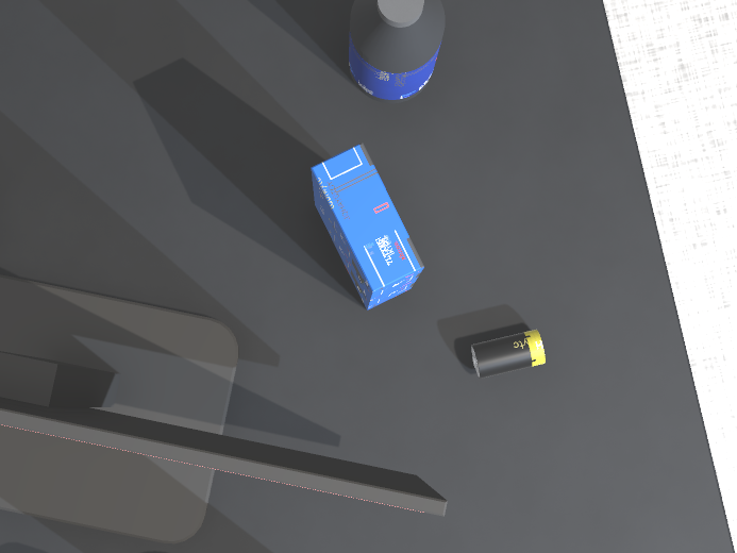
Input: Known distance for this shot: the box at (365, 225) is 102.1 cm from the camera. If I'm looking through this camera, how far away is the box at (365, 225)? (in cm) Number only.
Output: 102.1
